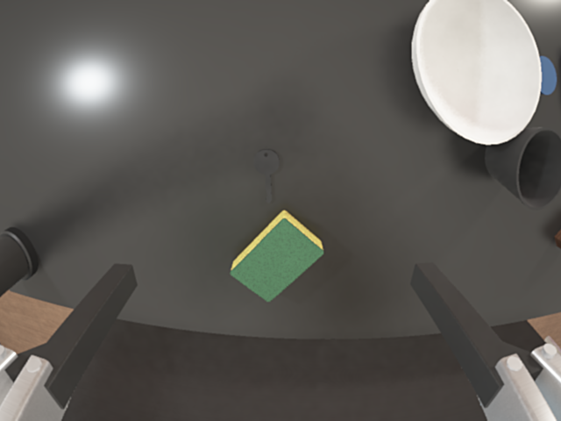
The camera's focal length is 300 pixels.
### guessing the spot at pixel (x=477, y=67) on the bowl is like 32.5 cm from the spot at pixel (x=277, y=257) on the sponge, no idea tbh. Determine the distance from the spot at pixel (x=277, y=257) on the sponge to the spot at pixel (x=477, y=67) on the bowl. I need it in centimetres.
Between the spot at pixel (x=277, y=257) on the sponge and the spot at pixel (x=477, y=67) on the bowl, the distance is 31.7 cm.

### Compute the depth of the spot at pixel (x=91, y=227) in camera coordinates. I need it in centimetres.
In camera coordinates, the spot at pixel (x=91, y=227) has a depth of 34.4 cm.

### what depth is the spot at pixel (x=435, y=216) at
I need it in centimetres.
Relative to the camera, the spot at pixel (x=435, y=216) sits at a depth of 33.3 cm.

